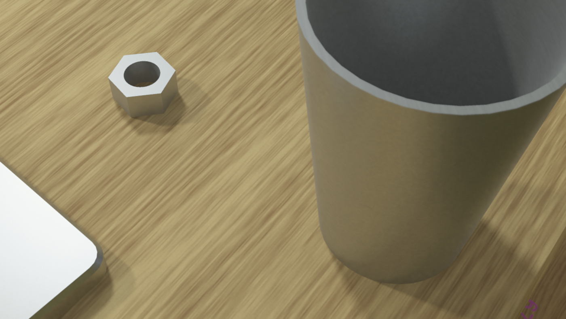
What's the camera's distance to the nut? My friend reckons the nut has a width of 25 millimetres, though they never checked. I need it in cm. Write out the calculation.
True size ≈ 2.9 cm
Endpoints: (110, 88), (176, 80)
Size in the image = sqrt((176 - 110)^2 + (88 - 80)^2) = 66 px
Focal length ≈ 770 px
Depth = focal length * true size / size in the image = 770 * 2.9 / 66 = 33.8 cm
